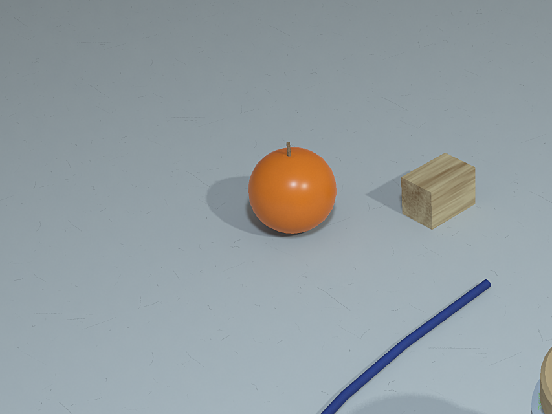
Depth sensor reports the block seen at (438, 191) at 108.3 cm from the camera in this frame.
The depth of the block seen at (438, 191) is 108.3 cm.
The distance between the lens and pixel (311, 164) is 107.9 cm.
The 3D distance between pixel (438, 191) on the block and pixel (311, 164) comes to 11.3 cm.
